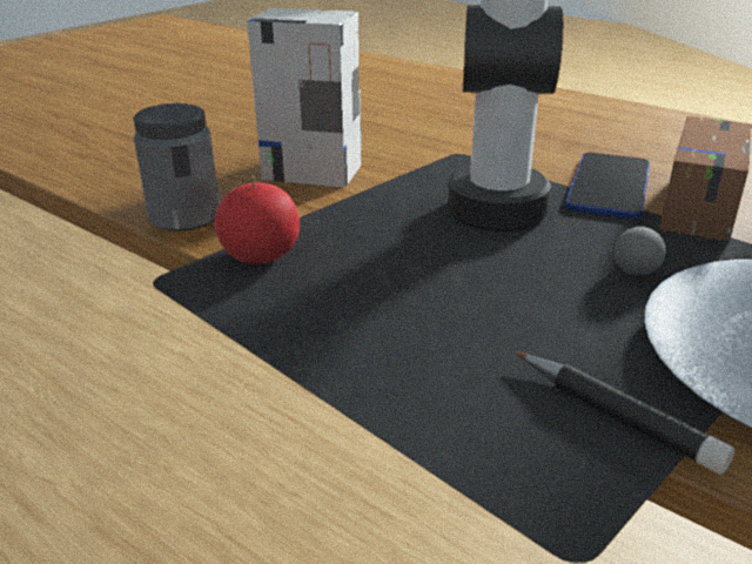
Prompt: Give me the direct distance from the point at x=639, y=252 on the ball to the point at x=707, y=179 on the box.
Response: about 12.1 cm

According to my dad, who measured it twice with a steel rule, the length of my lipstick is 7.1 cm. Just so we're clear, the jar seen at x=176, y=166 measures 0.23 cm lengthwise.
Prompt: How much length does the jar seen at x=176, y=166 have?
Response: It looks closer to 11.9 cm, so I'd double-check that 0.23 cm.

